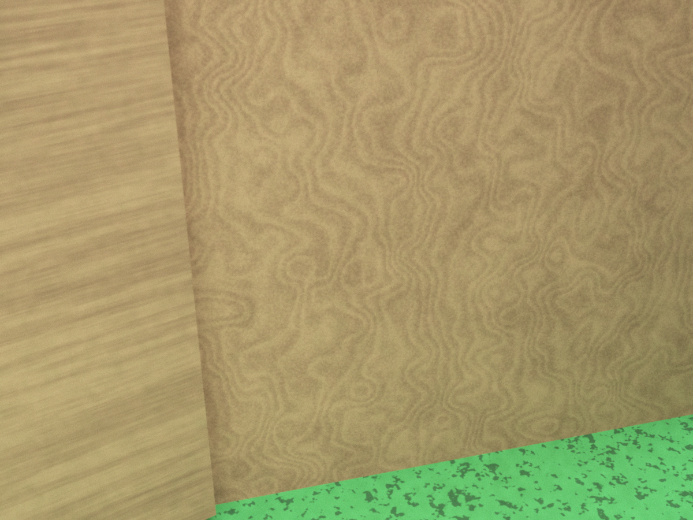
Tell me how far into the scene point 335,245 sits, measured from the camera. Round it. The distance from the camera to point 335,245 is 38 cm.
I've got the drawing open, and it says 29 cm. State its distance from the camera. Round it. The depth of point 335,245 is 29 cm.
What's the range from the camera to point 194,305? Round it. The depth of point 194,305 is 29 cm.
